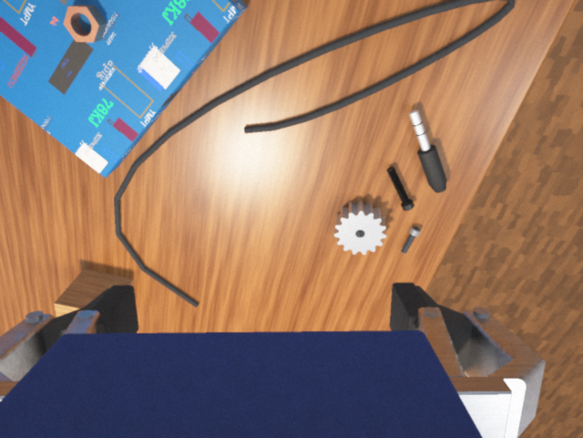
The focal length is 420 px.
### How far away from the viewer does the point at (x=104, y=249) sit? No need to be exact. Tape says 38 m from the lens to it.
That 38 m doesn't fit this picture. I'd estimate 38 cm.

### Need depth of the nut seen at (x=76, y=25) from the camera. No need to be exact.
26 cm

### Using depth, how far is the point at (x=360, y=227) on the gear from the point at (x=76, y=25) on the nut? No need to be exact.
23 cm

